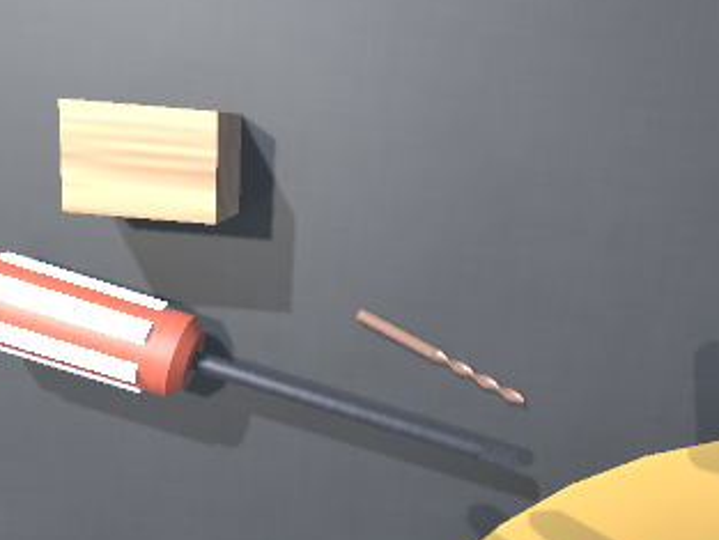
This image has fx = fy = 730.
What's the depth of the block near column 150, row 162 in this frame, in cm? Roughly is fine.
16 centimeters
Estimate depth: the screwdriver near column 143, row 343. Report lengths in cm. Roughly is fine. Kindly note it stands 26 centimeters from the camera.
26 centimeters
